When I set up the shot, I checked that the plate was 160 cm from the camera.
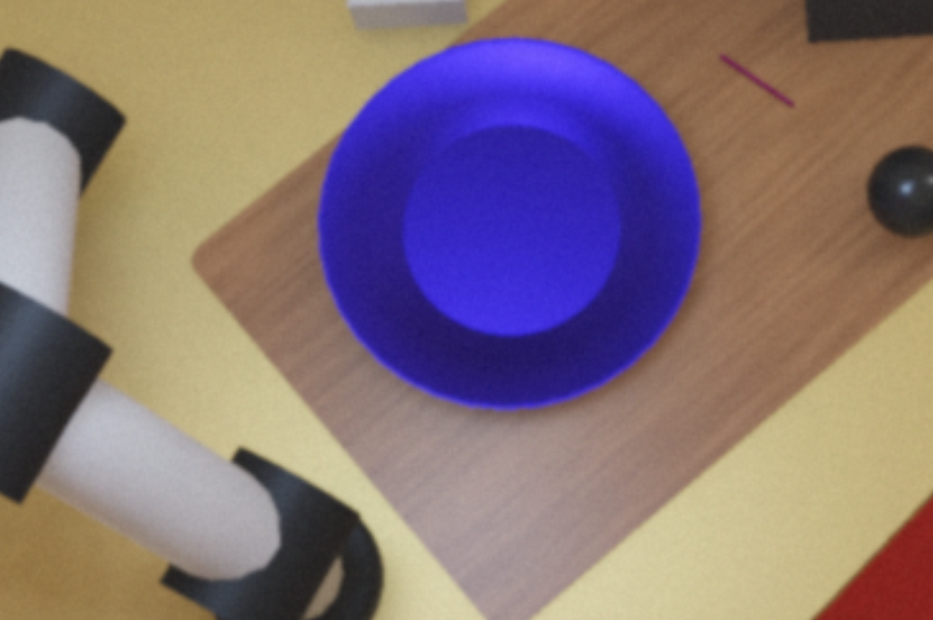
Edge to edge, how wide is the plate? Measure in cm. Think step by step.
Depth = 160.0 cm (your figure)
Opposite edges: (341, 139), (675, 306)
Size in the image = √((675 − 341)² + (306 − 139)²) = 373 px
Focal length ≈ 2620 px
Actual size = depth × size in the image ÷ focal length = 160.0 × 373 ÷ 2620 = 22.8 cm
